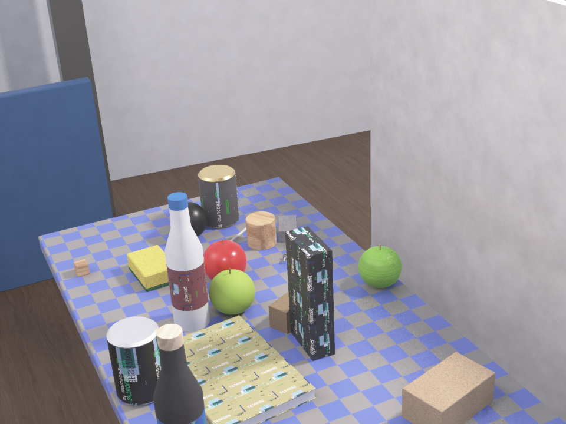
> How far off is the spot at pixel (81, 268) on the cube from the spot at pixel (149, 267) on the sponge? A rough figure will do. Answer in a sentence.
The Euclidean distance from the spot at pixel (149, 267) on the sponge to the spot at pixel (81, 268) on the cube measures 0.14 m.
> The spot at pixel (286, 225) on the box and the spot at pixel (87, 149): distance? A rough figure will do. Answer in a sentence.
The vector from the spot at pixel (286, 225) on the box to the spot at pixel (87, 149) has a length of 1.45 m.
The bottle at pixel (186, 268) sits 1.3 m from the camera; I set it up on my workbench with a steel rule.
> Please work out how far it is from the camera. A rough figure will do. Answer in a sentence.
Measured from the camera, the bottle at pixel (186, 268) is 1.3 m away.
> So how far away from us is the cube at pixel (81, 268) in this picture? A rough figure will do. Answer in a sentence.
In camera coordinates, the cube at pixel (81, 268) has a depth of 1.52 m.
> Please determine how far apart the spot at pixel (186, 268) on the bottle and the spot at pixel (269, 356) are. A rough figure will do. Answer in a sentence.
The straight-line distance between the spot at pixel (186, 268) on the bottle and the spot at pixel (269, 356) is 0.19 m.
